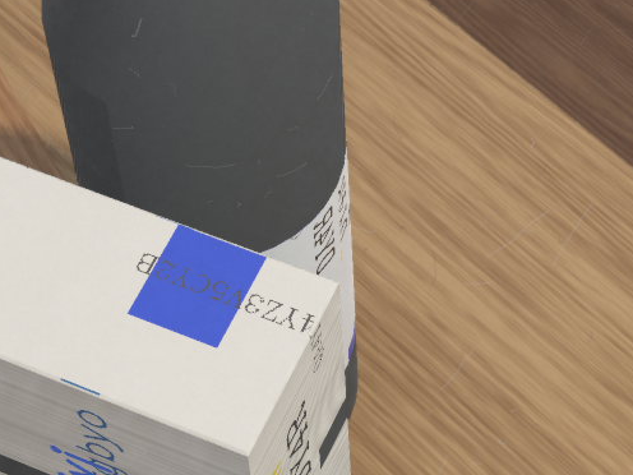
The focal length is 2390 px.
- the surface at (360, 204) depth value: 94.2 centimeters
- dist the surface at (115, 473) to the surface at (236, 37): 13.6 centimeters
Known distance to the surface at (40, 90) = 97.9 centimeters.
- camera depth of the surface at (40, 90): 97.9 centimeters
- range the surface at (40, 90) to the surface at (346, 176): 24.2 centimeters
